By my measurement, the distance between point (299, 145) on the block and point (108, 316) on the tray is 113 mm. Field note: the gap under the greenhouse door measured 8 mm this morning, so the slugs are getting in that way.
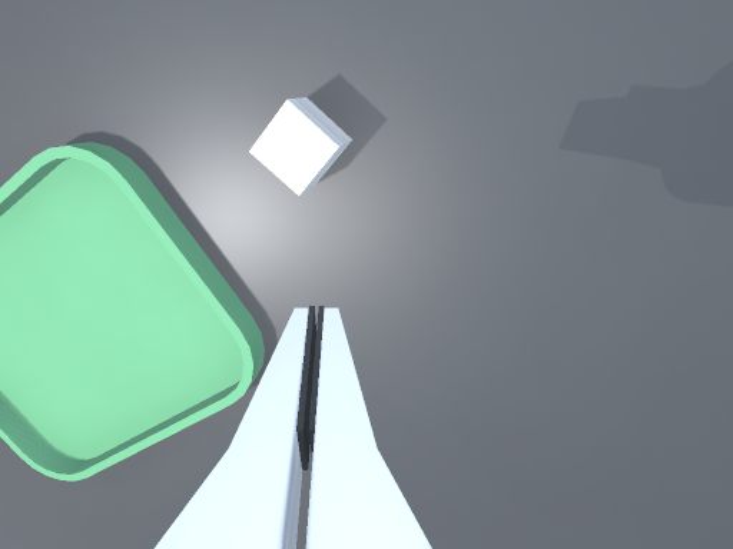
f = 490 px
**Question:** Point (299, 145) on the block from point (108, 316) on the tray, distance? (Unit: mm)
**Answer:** Straight line: 113 mm.

